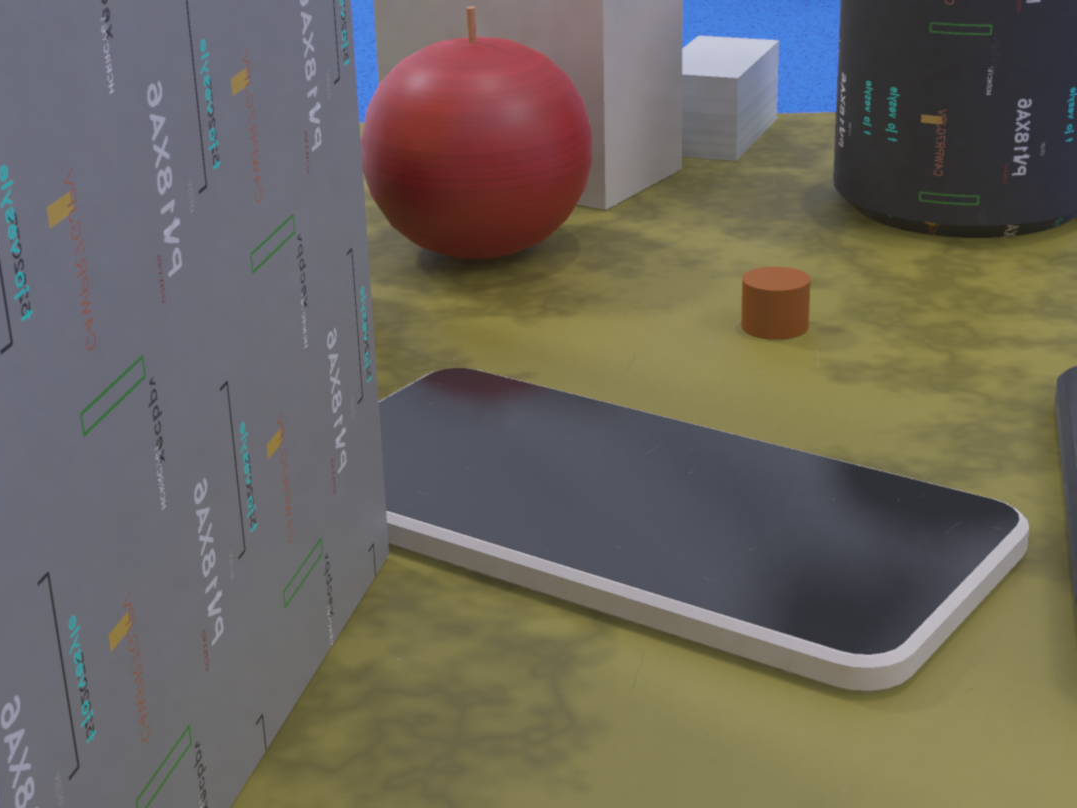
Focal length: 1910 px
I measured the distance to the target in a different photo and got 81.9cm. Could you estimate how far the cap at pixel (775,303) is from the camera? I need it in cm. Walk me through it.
Actual span: about 1.8 cm
Edges: (742, 302), (809, 304)
Span in the image = sqrt((809 - 742)^2 + (304 - 302)^2) = 67 px
Depth = focal length * actual span / span in the image = 1910 * 1.8 / 67 = 51.3 cm
